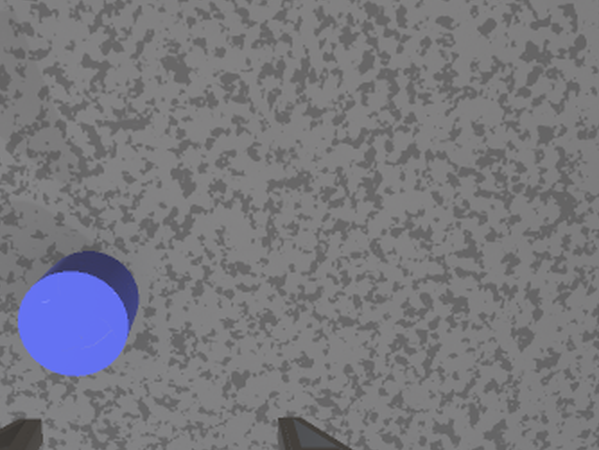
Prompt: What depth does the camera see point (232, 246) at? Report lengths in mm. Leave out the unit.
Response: 188

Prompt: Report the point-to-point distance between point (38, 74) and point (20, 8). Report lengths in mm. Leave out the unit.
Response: 19

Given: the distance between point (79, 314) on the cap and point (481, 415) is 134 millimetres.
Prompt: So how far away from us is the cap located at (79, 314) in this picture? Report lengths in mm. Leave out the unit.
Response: 161

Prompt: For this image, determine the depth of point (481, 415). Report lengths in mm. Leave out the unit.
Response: 210

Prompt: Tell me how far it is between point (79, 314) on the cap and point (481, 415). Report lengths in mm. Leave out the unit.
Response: 134

